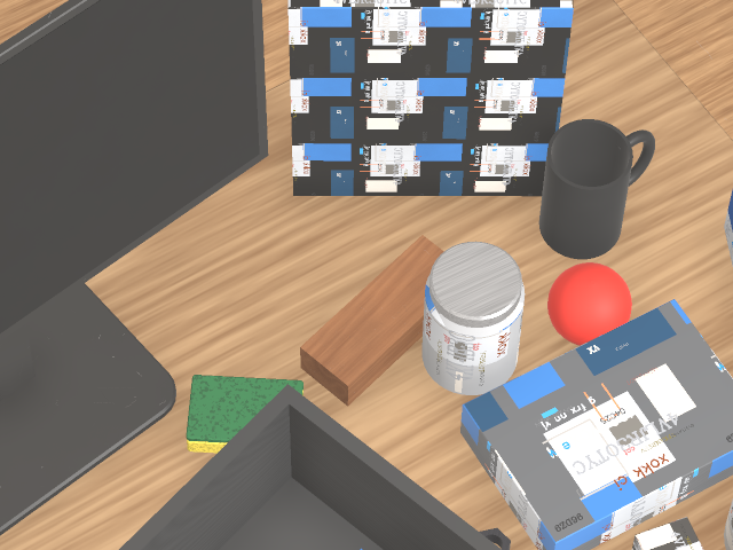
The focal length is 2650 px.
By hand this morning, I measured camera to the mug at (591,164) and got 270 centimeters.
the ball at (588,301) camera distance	259 centimeters
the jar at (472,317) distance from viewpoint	250 centimeters
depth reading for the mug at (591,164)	270 centimeters
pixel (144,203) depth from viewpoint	250 centimeters
